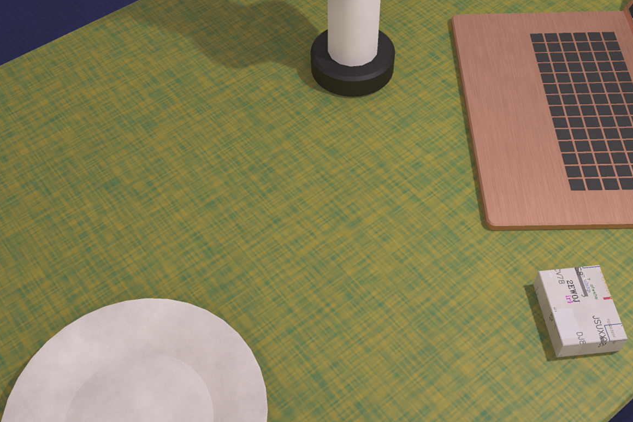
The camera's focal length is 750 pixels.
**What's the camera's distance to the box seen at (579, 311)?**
743 mm

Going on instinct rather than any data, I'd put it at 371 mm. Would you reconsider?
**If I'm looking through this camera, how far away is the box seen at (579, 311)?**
743 mm

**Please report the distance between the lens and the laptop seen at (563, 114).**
916 mm

